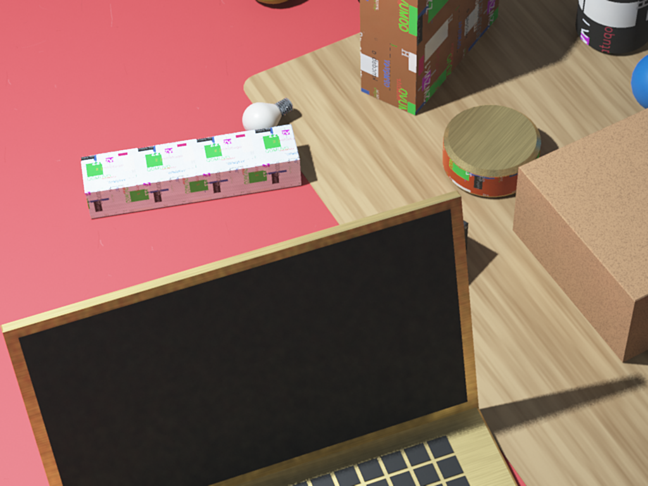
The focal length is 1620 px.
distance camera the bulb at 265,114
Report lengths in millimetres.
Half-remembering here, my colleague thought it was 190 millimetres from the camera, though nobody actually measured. 1445
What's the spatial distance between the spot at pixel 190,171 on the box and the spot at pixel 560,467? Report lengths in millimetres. 407
